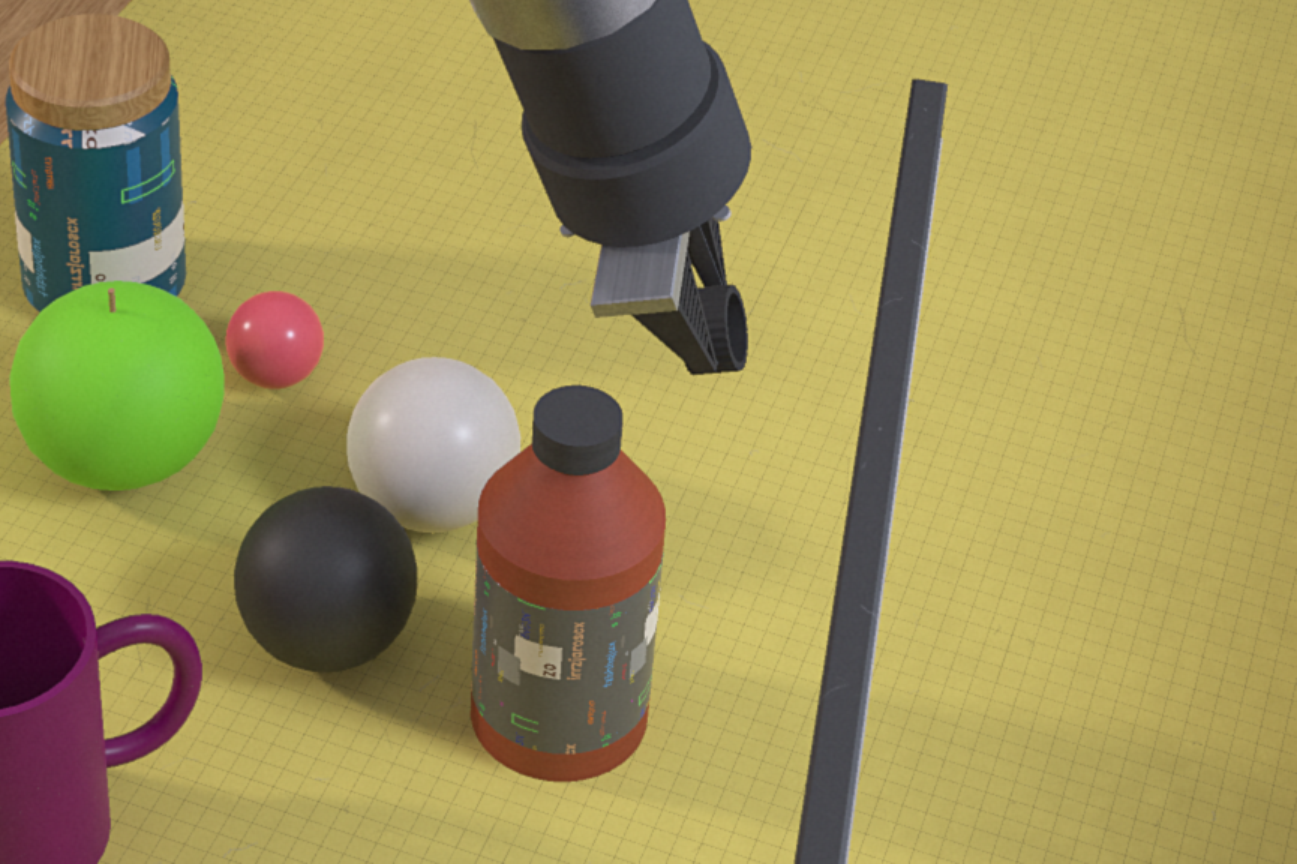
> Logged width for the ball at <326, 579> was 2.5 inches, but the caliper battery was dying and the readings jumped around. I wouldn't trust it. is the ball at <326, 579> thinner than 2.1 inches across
No
